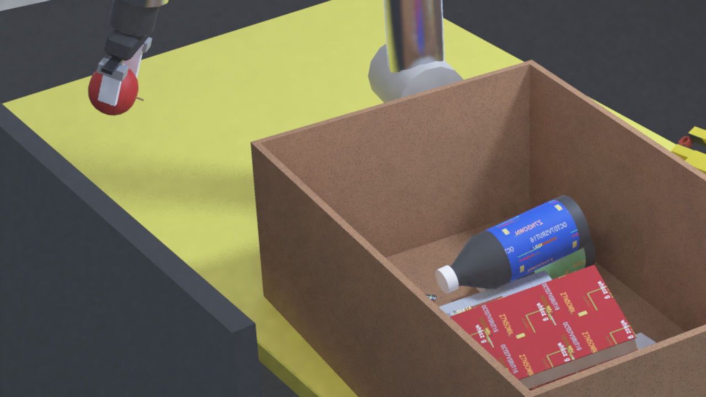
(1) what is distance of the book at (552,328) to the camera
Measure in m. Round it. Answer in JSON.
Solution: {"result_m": 1.9}
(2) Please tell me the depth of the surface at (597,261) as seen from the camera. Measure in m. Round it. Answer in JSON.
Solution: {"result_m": 2.3}
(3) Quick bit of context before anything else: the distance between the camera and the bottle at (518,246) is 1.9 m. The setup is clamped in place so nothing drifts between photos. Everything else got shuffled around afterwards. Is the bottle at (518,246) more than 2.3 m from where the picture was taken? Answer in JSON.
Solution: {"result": false}
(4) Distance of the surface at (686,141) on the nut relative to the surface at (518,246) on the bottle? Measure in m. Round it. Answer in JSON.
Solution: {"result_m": 0.4}
